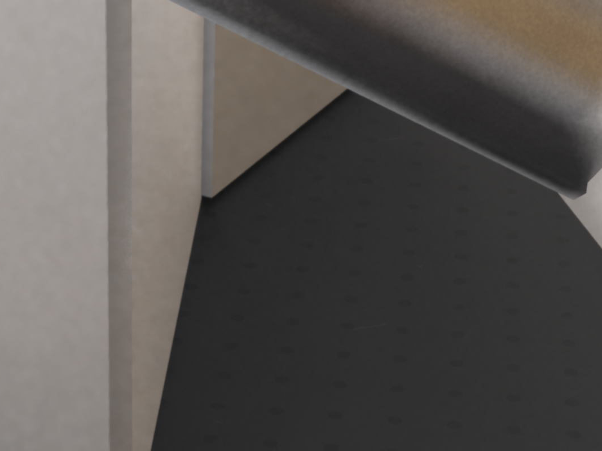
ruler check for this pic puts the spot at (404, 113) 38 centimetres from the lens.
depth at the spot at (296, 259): 68.5 centimetres
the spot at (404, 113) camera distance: 38 centimetres
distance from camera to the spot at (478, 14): 35.9 centimetres
